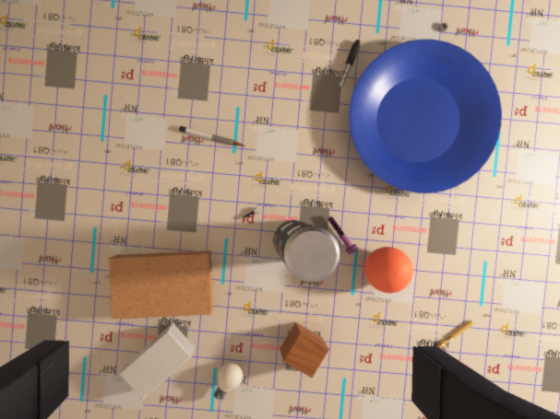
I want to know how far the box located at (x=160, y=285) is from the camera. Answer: Around 434 mm
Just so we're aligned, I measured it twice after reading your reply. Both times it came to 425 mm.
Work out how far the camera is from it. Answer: 425 mm
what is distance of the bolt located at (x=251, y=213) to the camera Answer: Around 458 mm
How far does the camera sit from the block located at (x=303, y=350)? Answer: Around 433 mm
